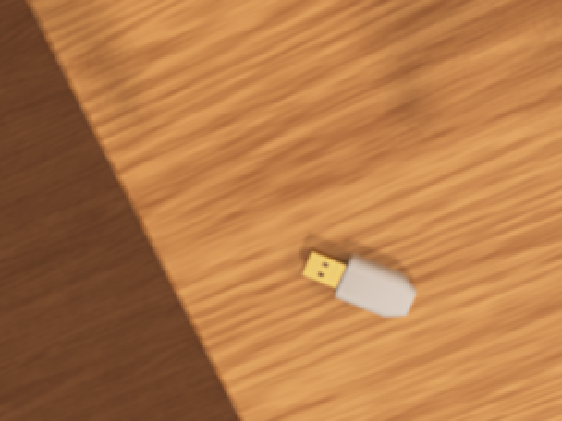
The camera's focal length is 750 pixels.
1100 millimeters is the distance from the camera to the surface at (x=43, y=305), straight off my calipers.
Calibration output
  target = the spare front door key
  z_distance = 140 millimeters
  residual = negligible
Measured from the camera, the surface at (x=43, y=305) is 1100 millimeters away.
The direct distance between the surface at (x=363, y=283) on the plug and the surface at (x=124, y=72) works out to 88 millimeters.
